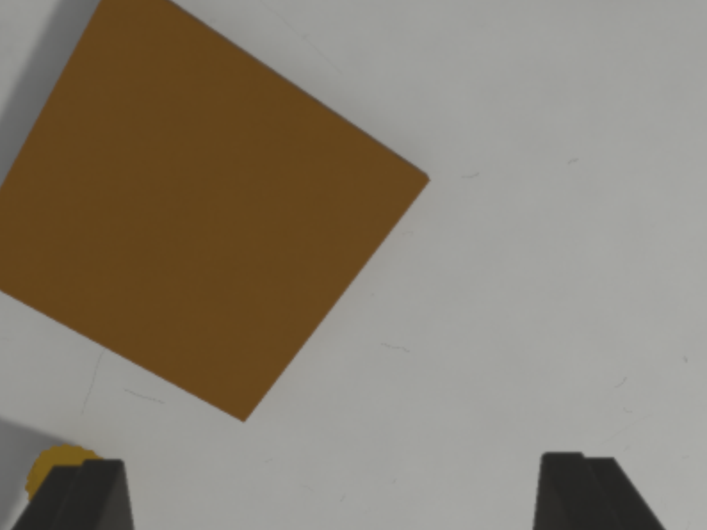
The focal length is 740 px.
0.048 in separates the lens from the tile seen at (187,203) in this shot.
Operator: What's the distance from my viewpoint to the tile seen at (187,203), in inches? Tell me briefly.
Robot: That 0.048 in doesn't fit this picture. I'd estimate 7.2 in.
